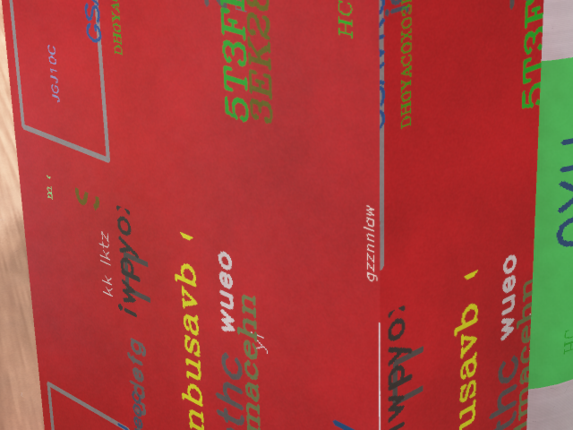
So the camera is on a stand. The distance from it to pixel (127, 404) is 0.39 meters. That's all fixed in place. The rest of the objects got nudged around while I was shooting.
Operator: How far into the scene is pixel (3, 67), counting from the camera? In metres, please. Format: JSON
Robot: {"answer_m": 0.78}
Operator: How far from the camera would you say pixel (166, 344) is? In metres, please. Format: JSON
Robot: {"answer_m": 0.369}
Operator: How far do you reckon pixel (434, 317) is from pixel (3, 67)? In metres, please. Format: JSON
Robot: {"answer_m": 0.498}
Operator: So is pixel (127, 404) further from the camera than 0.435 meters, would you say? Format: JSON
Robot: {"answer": false}
